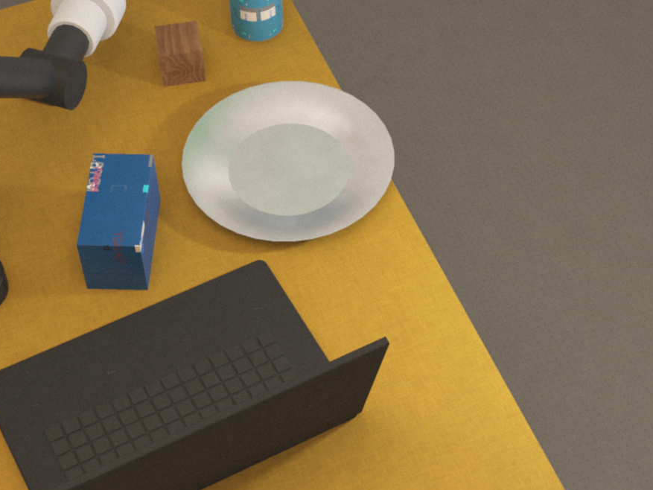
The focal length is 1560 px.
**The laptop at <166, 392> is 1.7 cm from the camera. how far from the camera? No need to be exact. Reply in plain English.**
1.7 cm can't be right. It looks like about 1.7 m.

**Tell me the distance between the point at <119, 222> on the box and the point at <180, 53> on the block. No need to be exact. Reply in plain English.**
0.3 m or so.

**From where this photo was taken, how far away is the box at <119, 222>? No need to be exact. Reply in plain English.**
The depth is 1.7 m.

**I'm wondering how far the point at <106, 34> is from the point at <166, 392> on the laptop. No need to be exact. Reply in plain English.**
approx 0.4 m

